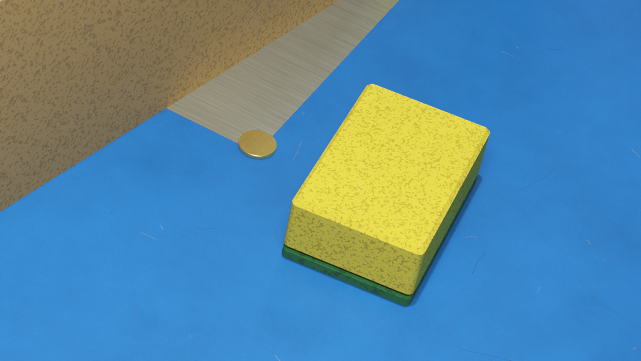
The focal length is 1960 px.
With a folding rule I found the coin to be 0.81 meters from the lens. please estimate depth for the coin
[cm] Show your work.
Distance = 81.0 cm (given)
There's nothing to calculate: the depth is 81.0 cm.
